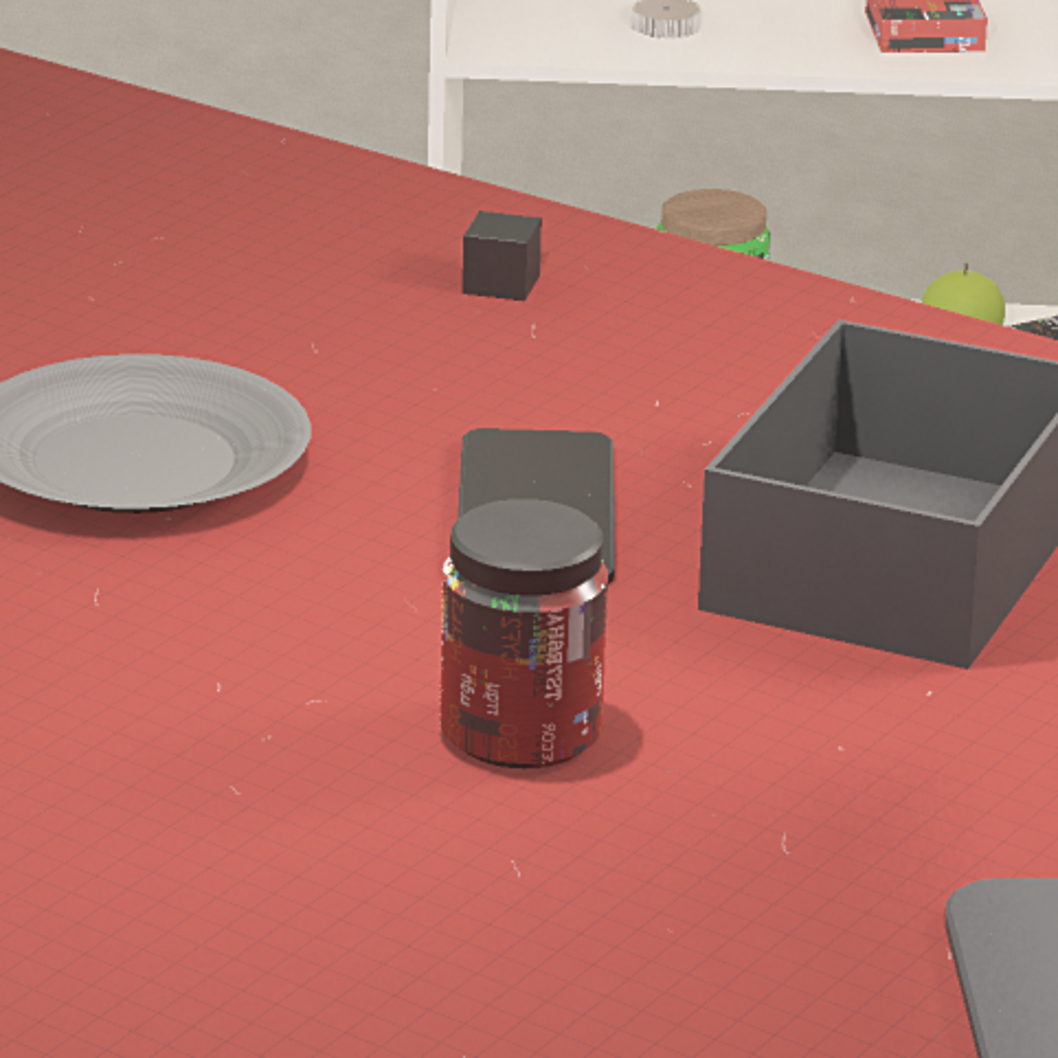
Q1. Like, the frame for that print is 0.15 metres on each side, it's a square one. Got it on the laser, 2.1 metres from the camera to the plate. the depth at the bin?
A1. 2.05 metres.

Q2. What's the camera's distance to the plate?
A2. According to the information above, 2.1 metres.

